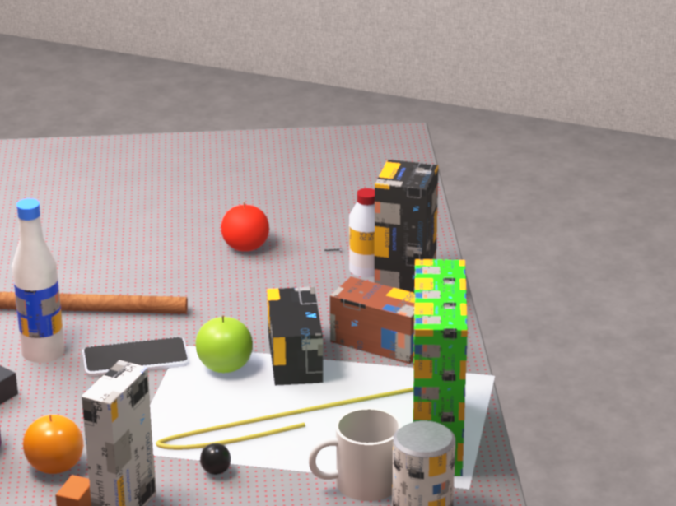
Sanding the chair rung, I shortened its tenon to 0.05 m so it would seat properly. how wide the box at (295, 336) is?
roughly 0.07 m

